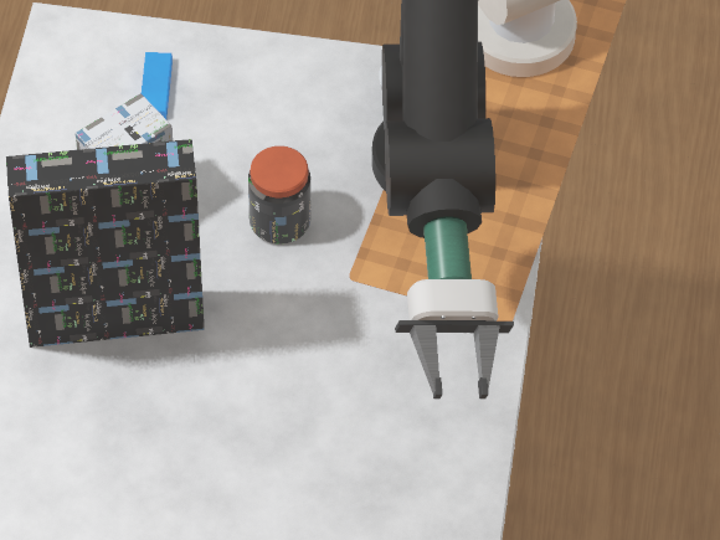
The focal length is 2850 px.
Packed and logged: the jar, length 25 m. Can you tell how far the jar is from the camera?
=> It's about 3.31 m away.
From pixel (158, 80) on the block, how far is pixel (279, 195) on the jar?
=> approx 0.29 m
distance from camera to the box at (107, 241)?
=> The camera is 3.15 m from the box at (107, 241).
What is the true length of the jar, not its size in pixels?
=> Roughly 0.12 m. The 25 m figure must have the wrong number or unit.
